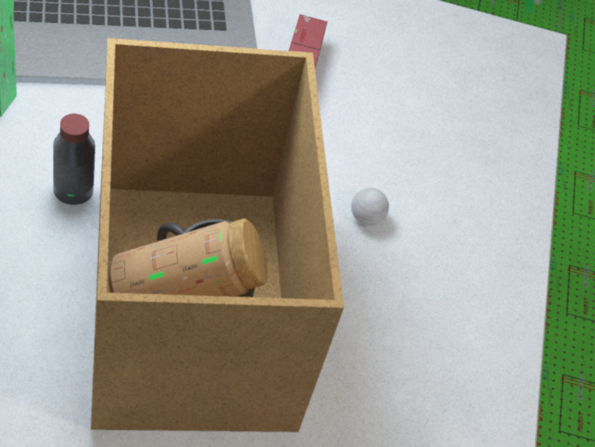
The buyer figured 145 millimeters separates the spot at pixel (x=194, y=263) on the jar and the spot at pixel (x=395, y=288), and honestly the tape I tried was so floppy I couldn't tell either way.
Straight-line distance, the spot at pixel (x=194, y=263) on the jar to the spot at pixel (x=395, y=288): 304 millimeters.
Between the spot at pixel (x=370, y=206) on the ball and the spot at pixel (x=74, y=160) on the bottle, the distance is 325 millimeters.
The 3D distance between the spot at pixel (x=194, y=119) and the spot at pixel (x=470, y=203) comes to 358 millimeters.
